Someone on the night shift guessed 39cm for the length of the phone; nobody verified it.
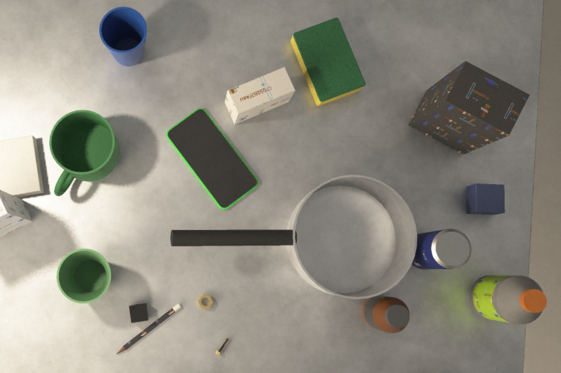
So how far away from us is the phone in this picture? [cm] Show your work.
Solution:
True size ≈ 14.8 cm
Edge pixels: (182, 119), (241, 197)
Size in pixels = √((241 - 182)² + (197 - 119)²) = 98 px
Focal length ≈ 800 px
Depth = focal length · true size / size in pixels = 800 · 14.8 / 98 = 120.8 cm
